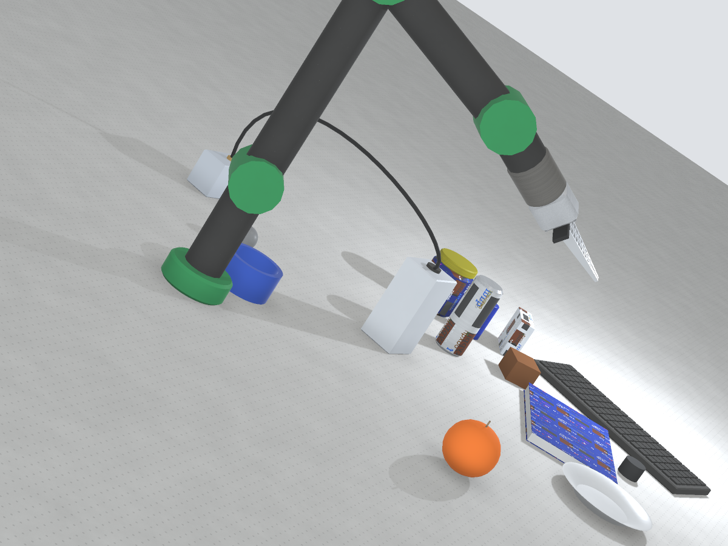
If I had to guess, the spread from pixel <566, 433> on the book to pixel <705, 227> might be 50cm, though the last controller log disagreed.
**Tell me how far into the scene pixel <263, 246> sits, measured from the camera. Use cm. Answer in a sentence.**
The distance between the lens and pixel <263, 246> is 270cm.

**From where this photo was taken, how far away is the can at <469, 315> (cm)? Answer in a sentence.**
The z-distance from the camera to the can at <469, 315> is 272cm.

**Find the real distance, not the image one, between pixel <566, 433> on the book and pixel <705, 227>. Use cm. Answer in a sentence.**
In the real scene, pixel <566, 433> on the book and pixel <705, 227> are separated by 302cm, point to point.

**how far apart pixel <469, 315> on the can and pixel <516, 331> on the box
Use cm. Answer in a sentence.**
As the crow flies, pixel <469, 315> on the can to pixel <516, 331> on the box is 20cm.

